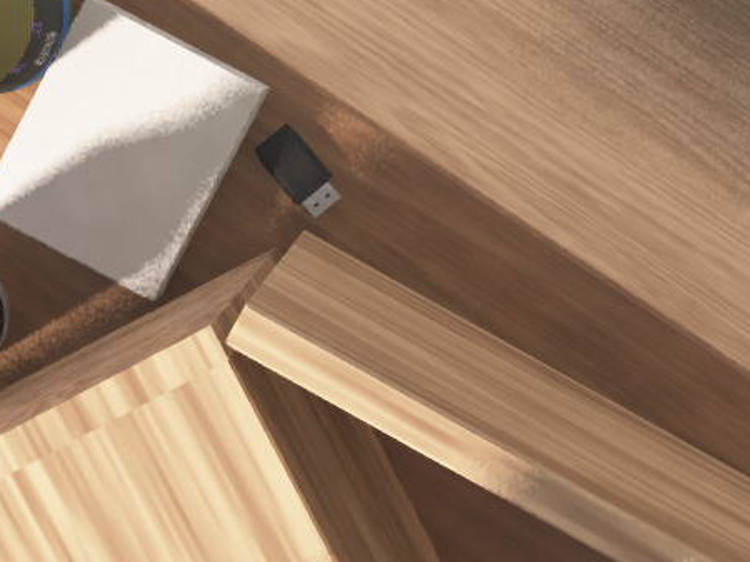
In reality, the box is 8 cm wide.
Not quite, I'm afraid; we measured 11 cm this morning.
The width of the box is 11 cm.
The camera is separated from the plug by 165 cm.
